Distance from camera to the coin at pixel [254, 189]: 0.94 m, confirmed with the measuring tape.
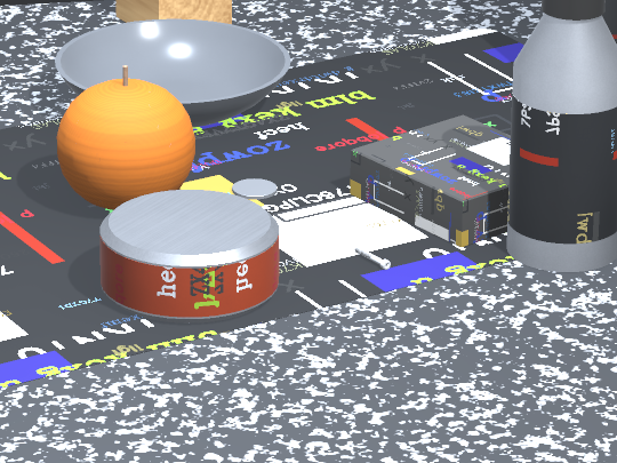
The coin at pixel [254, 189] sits 0.94 m from the camera.
